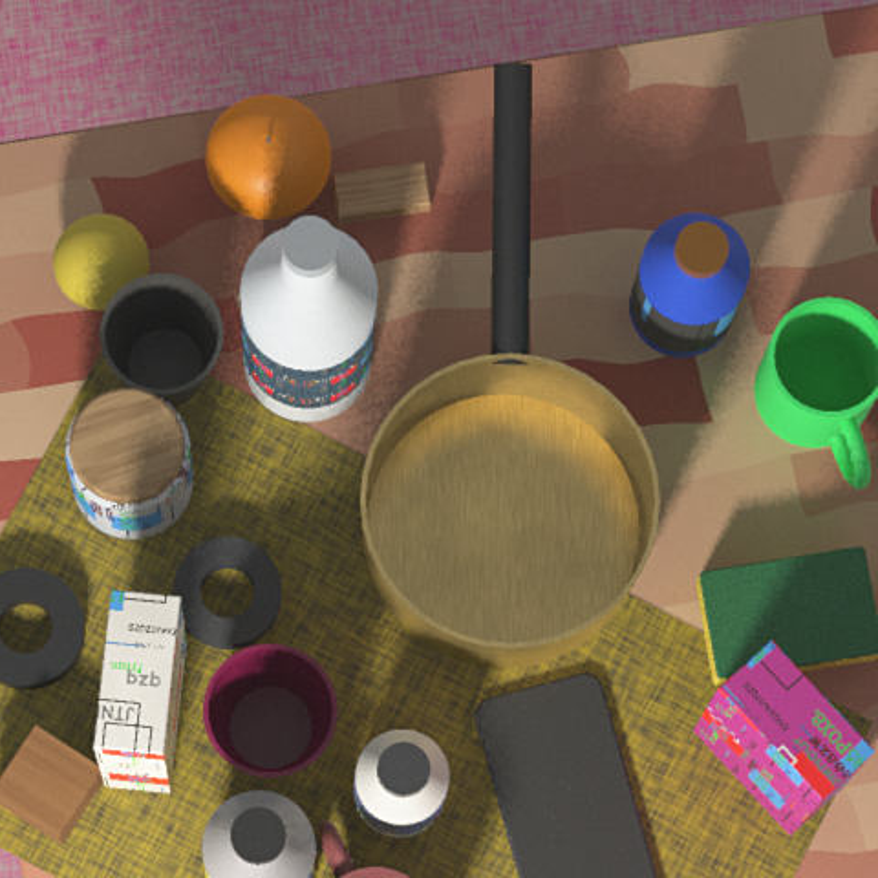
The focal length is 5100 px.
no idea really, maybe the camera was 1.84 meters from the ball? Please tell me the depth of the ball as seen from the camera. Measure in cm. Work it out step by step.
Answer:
True span ≈ 5.4 cm
Edge pixels: (62, 287), (134, 228)
Span in the image = √((134 − 62)² + (287 − 228)²) = 93 px
Distance = focal length × true span ÷ span in the image = 5100 × 5.4 ÷ 93 = 296.1 cm
